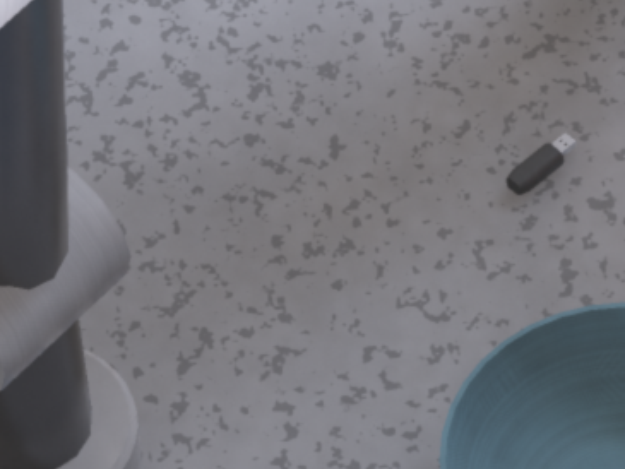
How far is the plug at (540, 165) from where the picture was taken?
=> Roughly 2.78 m
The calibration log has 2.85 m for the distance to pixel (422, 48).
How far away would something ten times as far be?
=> 28.5 m
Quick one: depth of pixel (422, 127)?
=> Roughly 2.82 m
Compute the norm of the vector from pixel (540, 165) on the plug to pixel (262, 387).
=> Roughly 0.2 m
